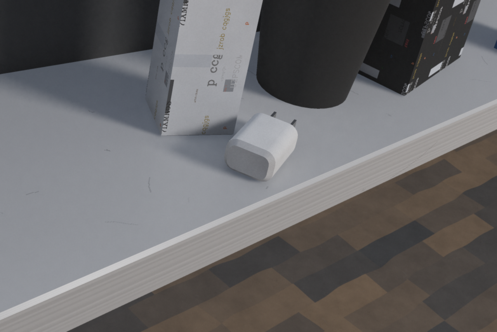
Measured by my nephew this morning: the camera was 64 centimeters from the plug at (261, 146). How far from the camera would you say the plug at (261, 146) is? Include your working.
Depth ≈ 64.0 cm (given)
Answer: 64.0 cm
